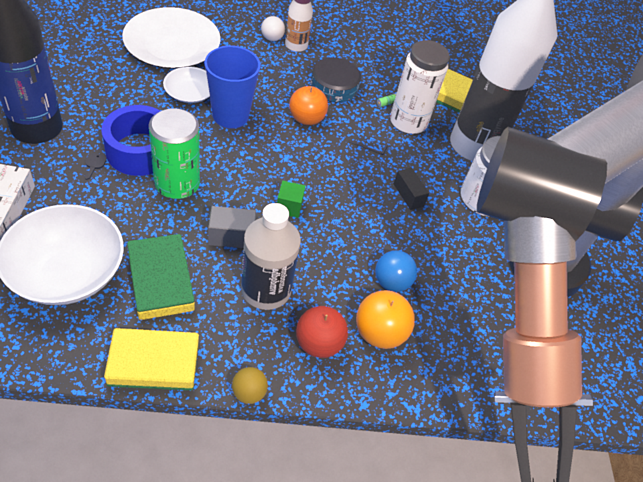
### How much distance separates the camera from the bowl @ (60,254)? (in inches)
About 35.3 inches from the camera.

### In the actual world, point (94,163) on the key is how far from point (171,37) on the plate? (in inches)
Approximately 12.8 inches.

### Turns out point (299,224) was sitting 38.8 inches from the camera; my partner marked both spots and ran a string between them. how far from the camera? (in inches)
That's given as 38.8 inches.

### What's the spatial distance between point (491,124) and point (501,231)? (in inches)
I get 6.6 inches.

